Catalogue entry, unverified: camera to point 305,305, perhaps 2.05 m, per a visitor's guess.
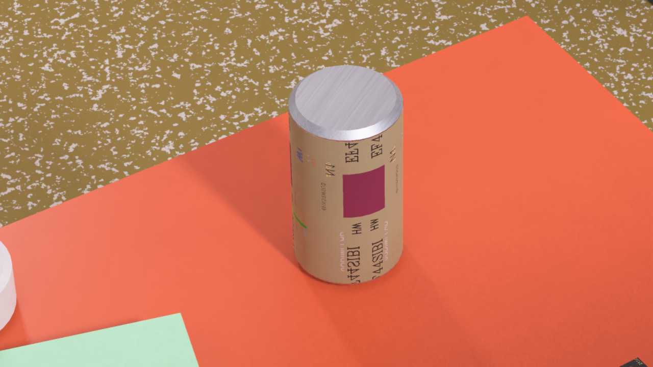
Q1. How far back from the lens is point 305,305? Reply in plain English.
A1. Point 305,305 sits 1.53 m from the camera.

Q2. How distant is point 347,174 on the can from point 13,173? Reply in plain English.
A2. Taking depth into account, point 347,174 on the can and point 13,173 are 1.38 m apart.

